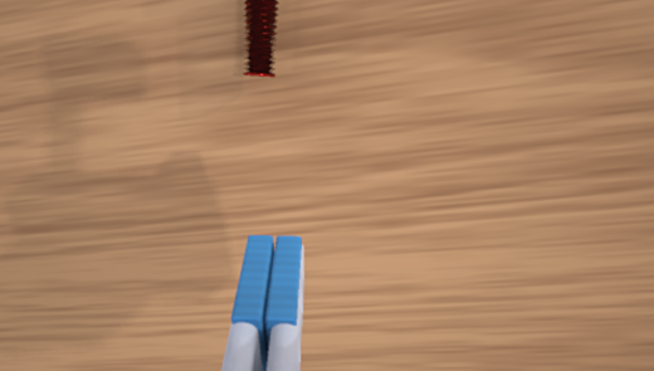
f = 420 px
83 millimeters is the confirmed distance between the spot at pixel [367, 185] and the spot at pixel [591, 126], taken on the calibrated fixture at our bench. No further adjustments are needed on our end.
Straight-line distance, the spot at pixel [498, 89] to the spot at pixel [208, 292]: 149 millimeters.
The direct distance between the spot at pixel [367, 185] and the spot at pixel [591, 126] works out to 83 millimeters.
